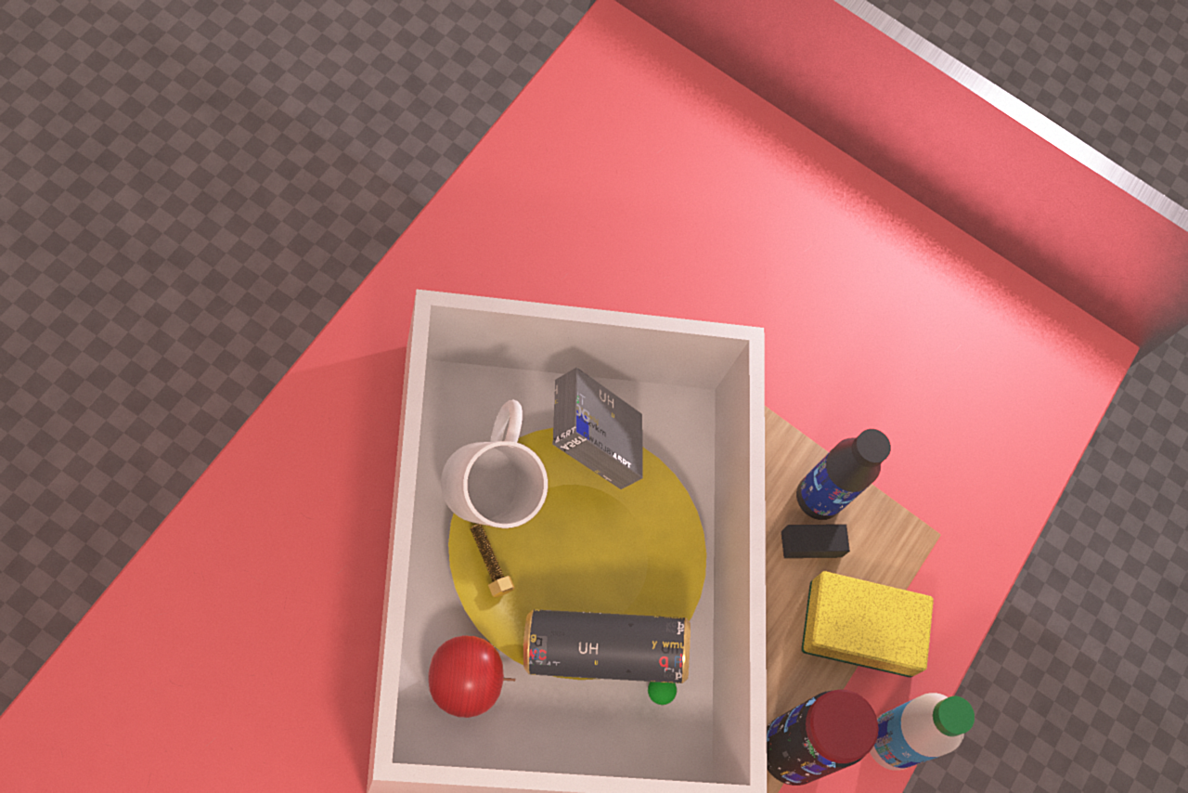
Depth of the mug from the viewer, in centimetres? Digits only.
130
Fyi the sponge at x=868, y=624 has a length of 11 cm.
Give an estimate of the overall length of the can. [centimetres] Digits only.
13
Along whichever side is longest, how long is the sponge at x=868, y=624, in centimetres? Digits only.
11
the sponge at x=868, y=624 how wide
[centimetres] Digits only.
7
